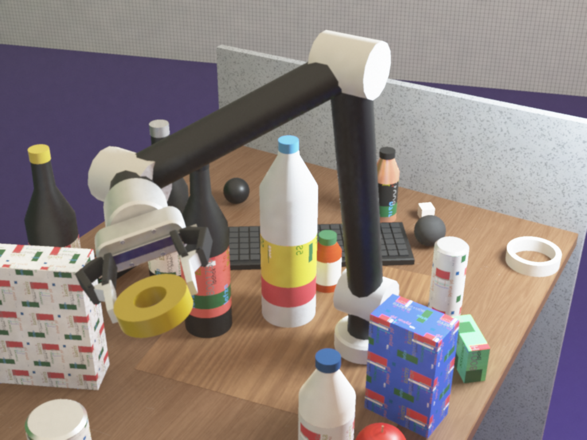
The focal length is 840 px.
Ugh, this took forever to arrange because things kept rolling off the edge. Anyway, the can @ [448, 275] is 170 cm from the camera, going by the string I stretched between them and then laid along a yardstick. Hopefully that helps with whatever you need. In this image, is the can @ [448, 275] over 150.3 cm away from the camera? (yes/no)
Yes.

